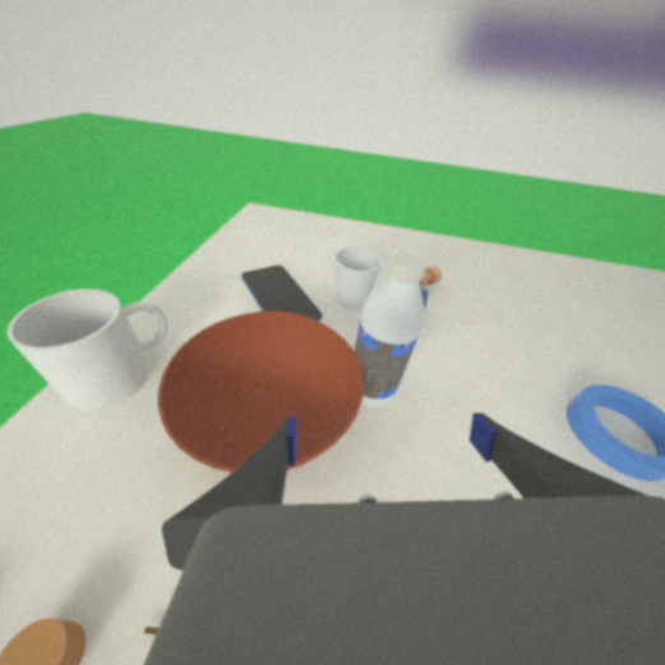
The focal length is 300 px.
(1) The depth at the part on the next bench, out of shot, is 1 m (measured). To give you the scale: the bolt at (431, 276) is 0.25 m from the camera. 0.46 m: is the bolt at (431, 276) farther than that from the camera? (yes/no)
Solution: no
